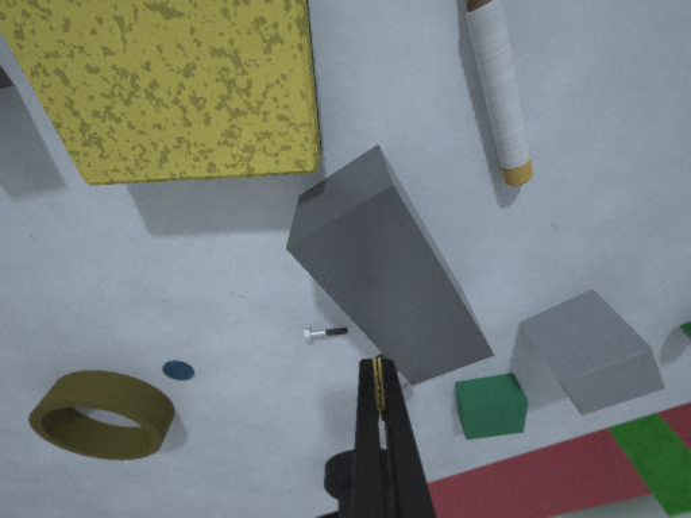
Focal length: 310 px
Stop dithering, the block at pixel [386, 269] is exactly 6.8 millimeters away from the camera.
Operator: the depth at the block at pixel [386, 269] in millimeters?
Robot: About 122 millimeters, going by the photo. Is 6.8 millimeters a typo?
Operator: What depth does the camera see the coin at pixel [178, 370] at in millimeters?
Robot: 230 millimeters
